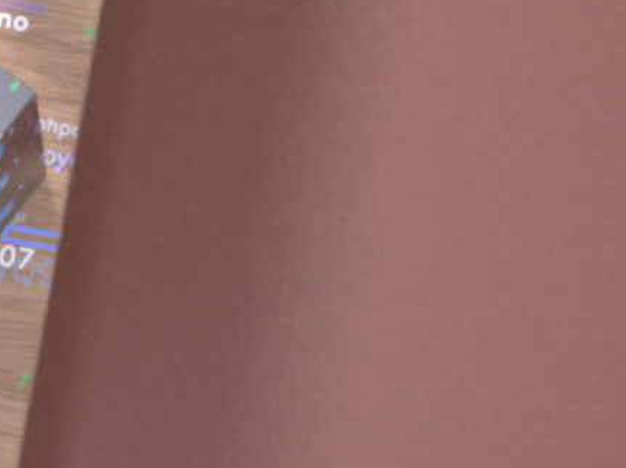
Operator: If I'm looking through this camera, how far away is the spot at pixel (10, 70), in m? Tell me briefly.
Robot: The spot at pixel (10, 70) sits 1.98 metres from the camera.
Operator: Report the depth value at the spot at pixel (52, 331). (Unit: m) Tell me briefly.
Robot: Along the camera's viewing axis, the spot at pixel (52, 331) is 2.64 metres out.
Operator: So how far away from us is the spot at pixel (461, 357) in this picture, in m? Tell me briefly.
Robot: The distance from the camera to the spot at pixel (461, 357) is 2.65 metres.
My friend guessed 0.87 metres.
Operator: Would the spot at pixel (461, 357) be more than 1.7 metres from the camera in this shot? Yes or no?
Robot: yes
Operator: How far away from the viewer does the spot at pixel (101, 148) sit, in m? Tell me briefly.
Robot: The camera sees the spot at pixel (101, 148) at a depth of 2.67 metres.
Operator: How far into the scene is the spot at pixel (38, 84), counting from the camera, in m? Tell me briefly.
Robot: The depth of the spot at pixel (38, 84) is 1.98 metres.
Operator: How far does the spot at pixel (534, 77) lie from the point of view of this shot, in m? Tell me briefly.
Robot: The camera is separated from the spot at pixel (534, 77) by 2.7 metres.
